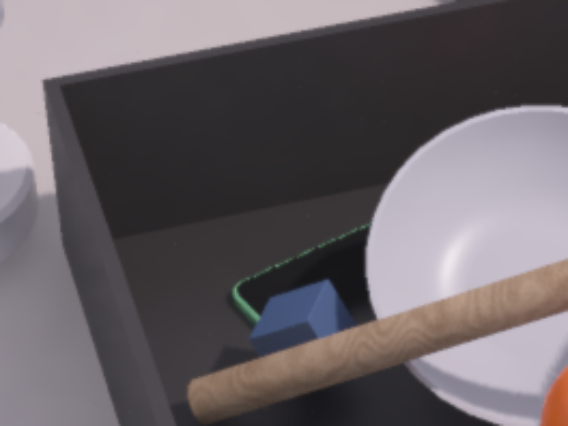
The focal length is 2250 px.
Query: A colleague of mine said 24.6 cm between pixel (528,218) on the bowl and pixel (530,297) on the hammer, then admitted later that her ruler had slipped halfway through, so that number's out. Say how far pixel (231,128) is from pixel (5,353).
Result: About 18.1 cm.
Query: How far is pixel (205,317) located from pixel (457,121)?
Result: About 19.7 cm.
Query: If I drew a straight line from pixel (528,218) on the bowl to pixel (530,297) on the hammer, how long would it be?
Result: About 13.4 cm.
